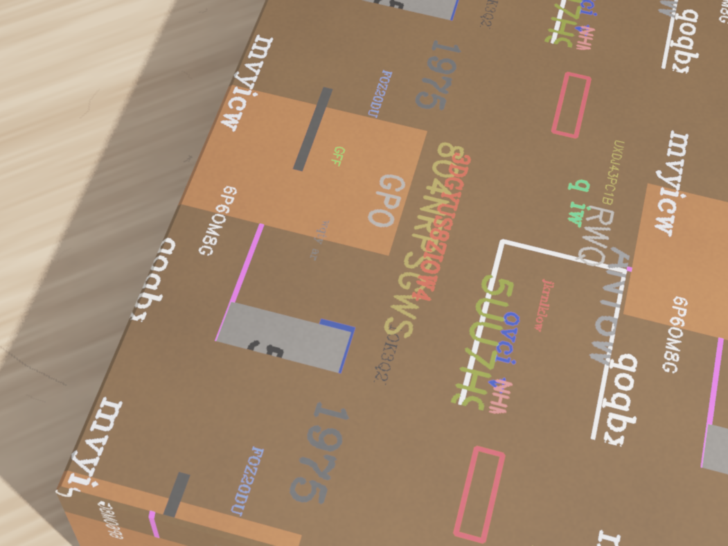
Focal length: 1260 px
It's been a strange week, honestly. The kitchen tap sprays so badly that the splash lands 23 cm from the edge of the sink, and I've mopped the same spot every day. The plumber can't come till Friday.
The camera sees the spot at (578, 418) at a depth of 21 cm.
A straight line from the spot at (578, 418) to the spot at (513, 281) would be 3 cm long.
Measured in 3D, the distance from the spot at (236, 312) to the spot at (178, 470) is 3 cm.
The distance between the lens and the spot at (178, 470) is 20 cm.
